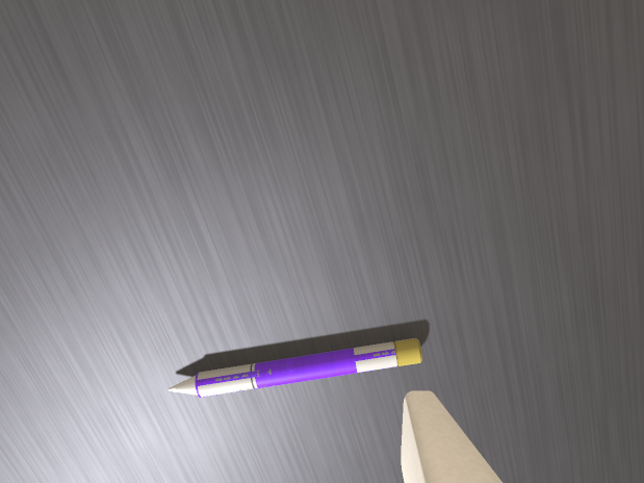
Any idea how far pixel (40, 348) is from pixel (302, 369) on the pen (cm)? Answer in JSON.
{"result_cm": 11.5}

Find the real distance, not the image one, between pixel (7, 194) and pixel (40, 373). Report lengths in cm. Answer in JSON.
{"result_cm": 8.3}

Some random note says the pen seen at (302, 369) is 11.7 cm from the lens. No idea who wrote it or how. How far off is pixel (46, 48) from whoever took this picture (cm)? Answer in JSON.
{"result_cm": 17.7}

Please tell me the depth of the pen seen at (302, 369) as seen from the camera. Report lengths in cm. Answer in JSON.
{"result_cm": 21.6}

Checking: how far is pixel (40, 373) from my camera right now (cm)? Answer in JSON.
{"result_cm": 22.7}

